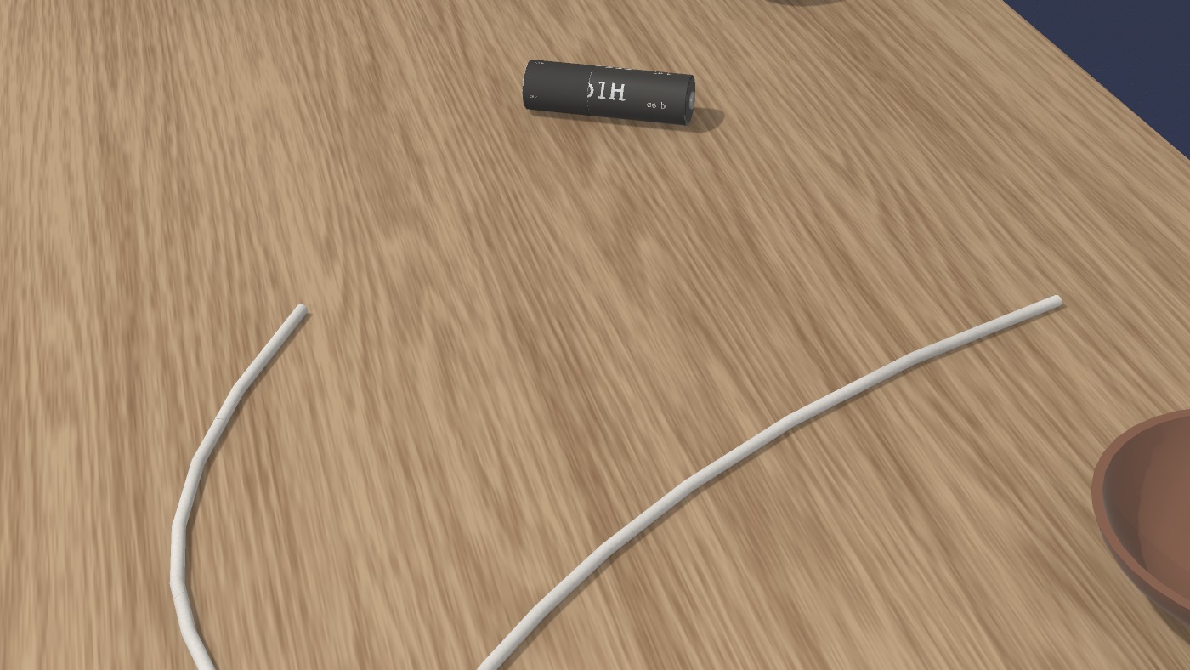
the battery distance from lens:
66.7cm
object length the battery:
7.3cm
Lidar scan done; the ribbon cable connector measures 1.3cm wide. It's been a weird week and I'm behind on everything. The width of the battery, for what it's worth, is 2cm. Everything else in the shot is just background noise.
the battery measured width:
2cm
